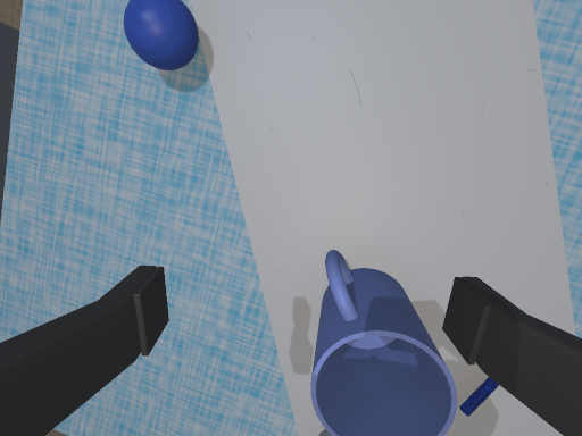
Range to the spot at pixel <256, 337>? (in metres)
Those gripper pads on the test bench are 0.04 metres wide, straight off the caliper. 0.306 metres
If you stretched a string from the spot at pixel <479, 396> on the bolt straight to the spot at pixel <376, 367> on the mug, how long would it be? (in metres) 0.1 metres
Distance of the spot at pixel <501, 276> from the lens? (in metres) 0.259 metres
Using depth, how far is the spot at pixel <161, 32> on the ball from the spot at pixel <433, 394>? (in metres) 0.316 metres
